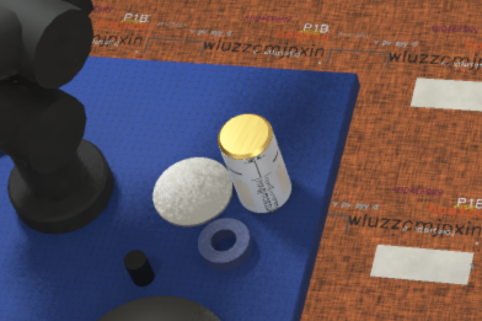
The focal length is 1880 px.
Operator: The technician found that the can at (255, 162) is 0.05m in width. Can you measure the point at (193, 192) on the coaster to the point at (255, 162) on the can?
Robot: ~0.11m
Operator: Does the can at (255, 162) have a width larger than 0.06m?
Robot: no
